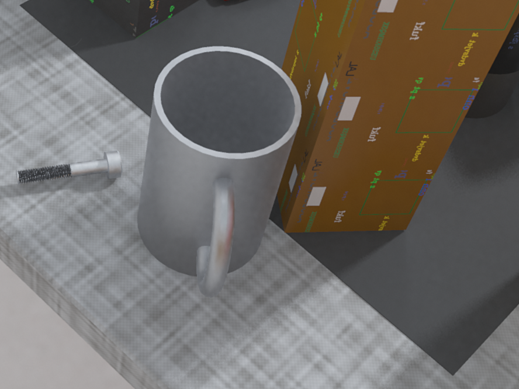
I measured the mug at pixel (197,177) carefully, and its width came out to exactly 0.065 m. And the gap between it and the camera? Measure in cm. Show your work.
Actual span ~ 6.5 cm (your figure)
Edge pixels: (146, 148), (277, 189)
Span in pixels = sqrt((277 - 146)**2 + (189 - 148)**2) = 137 px
Focal length ~ 990 px
Distance = focal length * actual span / span in pixels = 990 * 6.5 / 137 = 47.0 cm
